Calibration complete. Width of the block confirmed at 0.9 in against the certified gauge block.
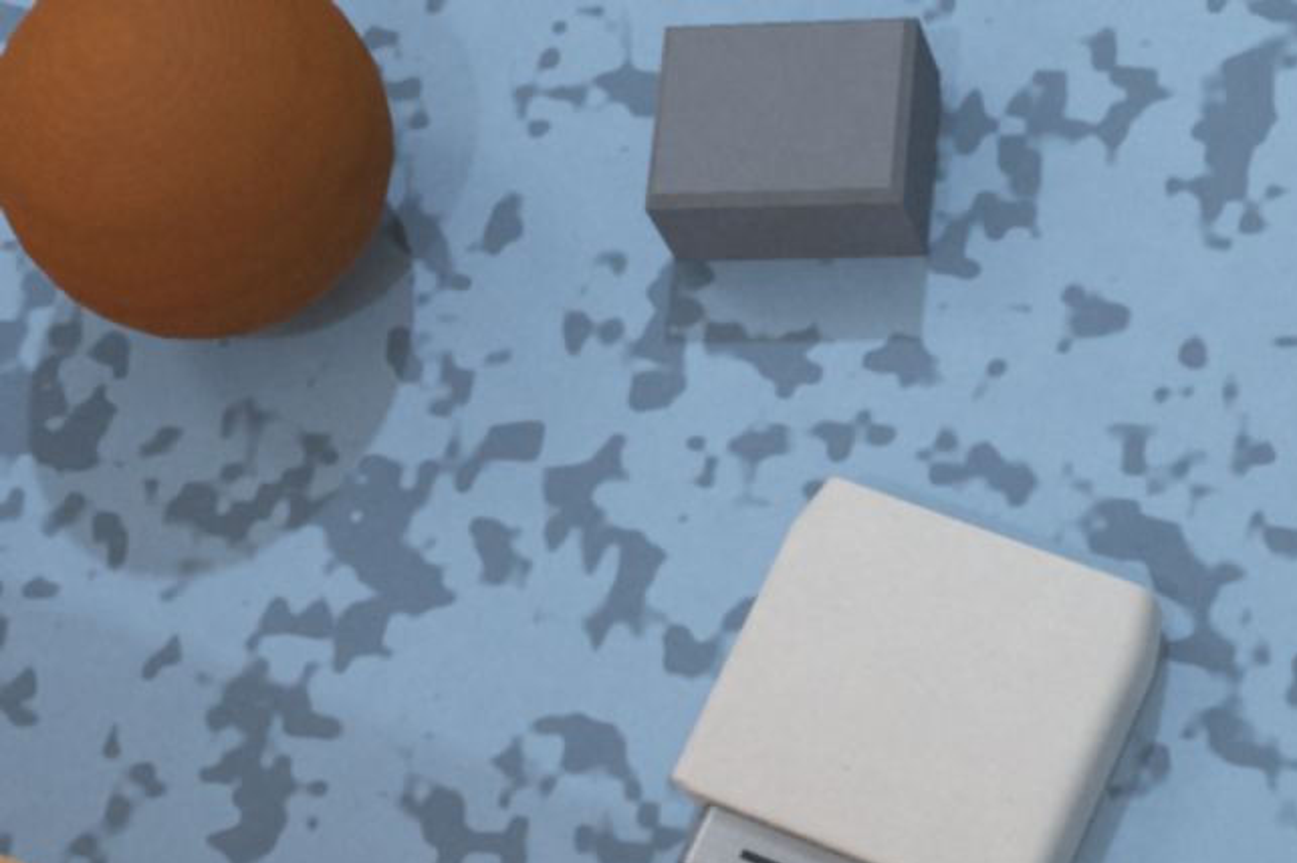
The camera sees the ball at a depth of 9.6 in.
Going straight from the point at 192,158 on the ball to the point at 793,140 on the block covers 1.8 in.
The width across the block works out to 0.9 in.
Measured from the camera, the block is 10 in away.
